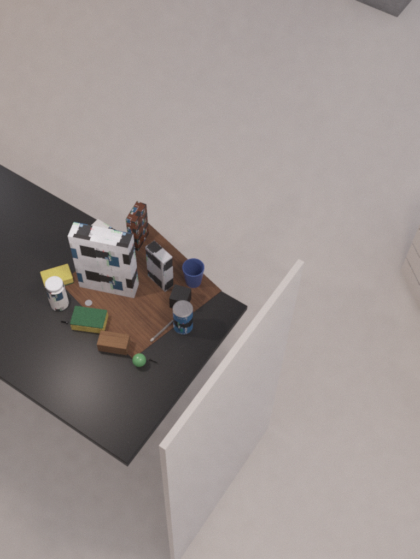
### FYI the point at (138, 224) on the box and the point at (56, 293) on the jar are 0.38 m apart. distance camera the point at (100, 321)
About 2.52 m

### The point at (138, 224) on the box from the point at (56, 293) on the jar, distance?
0.38 m

